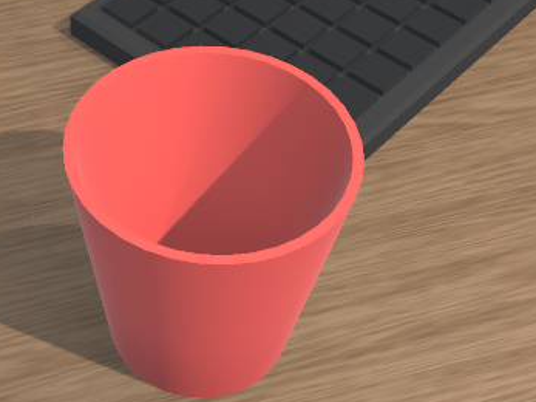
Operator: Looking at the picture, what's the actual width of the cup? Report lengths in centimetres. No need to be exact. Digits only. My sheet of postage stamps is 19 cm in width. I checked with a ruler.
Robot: 8
